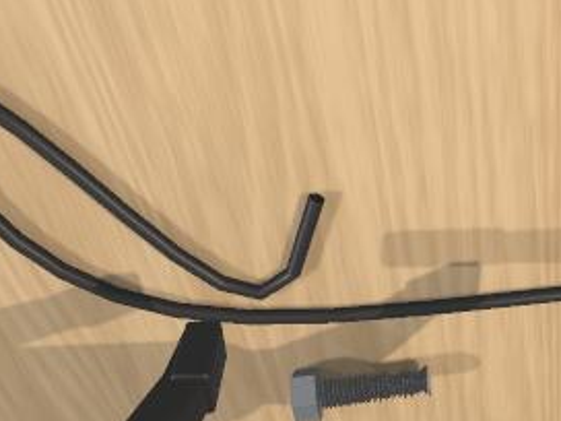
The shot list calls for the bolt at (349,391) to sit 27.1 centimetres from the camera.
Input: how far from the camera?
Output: 21.2 centimetres
